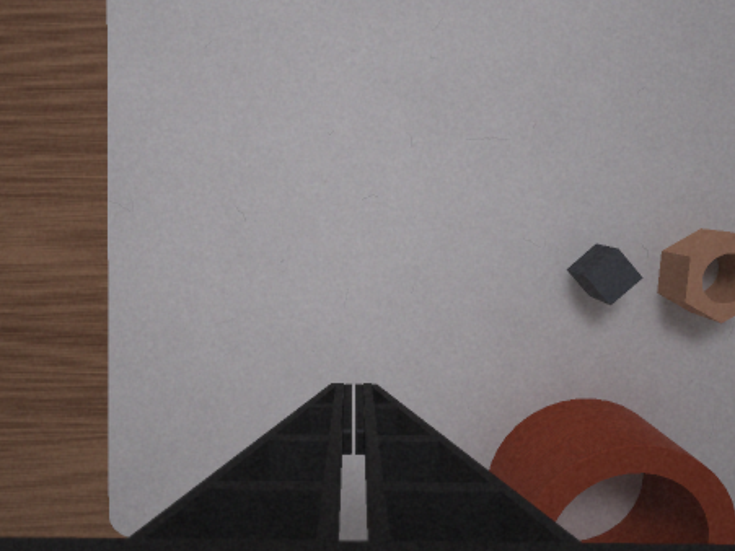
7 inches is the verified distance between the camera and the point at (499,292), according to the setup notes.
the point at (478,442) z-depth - 7 inches
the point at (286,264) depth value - 7 inches
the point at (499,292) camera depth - 7 inches
